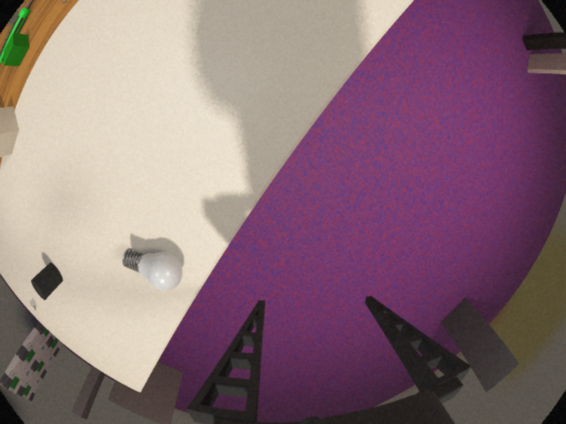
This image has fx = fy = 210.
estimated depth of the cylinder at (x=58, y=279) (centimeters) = 12.6
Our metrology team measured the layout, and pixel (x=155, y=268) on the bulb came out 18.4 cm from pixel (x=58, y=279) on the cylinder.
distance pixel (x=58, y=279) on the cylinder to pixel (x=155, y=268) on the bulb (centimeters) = 18.4
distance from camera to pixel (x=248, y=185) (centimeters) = 11.2
